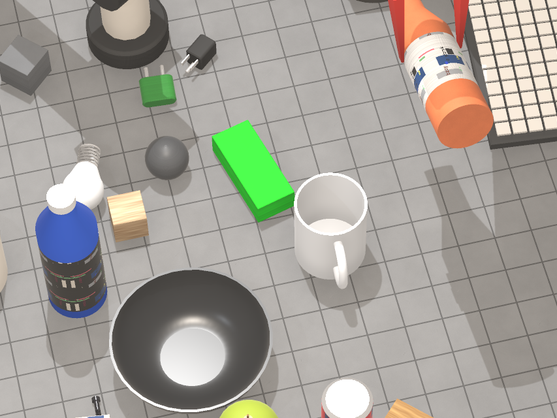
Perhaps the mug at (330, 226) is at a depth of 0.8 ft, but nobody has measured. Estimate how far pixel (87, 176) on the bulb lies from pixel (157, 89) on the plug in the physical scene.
0.5 ft
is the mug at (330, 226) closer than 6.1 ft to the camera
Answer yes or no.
No
